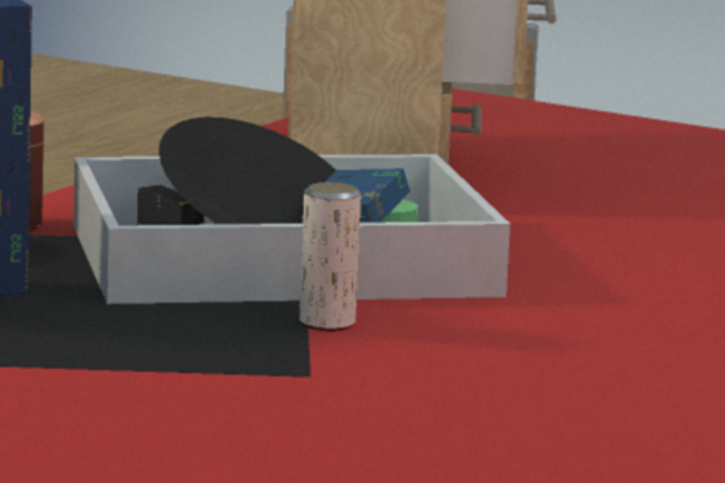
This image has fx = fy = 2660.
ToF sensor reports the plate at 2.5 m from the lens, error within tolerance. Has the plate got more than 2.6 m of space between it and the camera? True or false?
false
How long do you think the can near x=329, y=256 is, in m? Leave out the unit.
0.13
